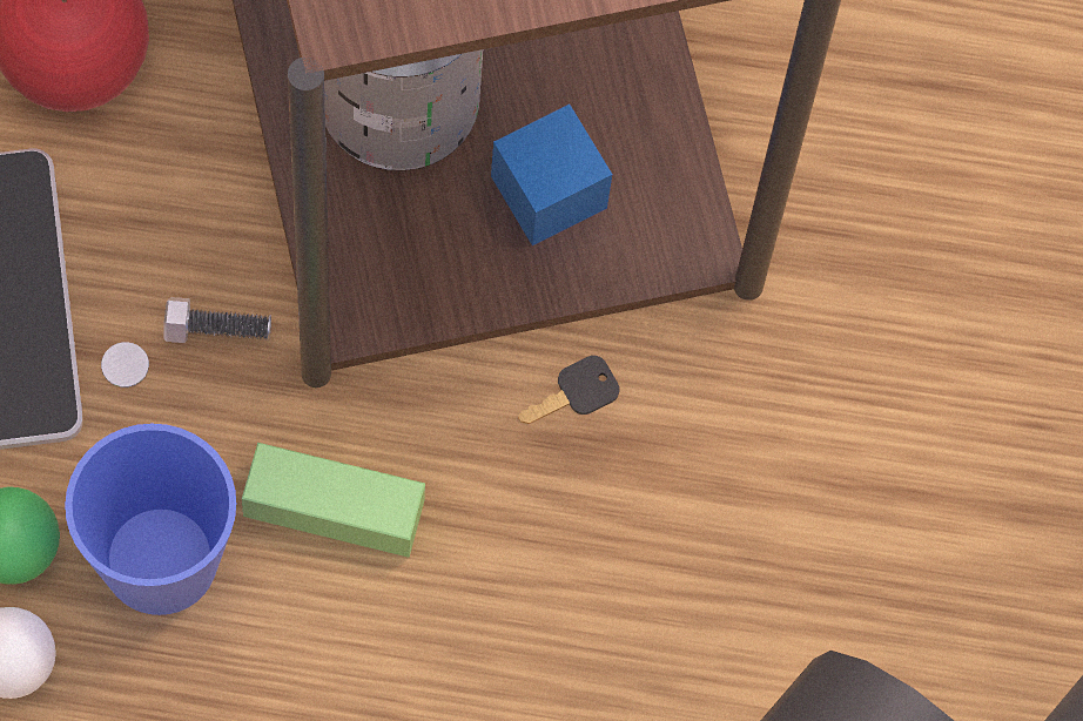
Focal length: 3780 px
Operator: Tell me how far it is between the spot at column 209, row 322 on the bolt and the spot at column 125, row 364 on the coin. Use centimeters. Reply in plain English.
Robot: Approximately 4 cm.
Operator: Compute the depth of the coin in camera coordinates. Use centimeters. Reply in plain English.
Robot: The camera is 171 cm from the coin.
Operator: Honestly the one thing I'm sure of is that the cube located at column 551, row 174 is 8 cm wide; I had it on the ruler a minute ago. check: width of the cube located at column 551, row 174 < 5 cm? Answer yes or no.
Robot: No.
